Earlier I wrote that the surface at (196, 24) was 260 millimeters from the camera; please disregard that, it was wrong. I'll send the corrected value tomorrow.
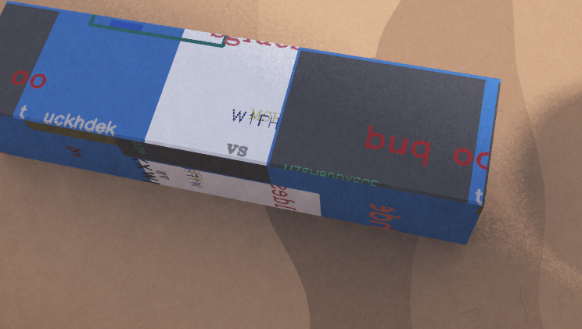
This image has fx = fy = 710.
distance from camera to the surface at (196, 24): 297 millimeters.
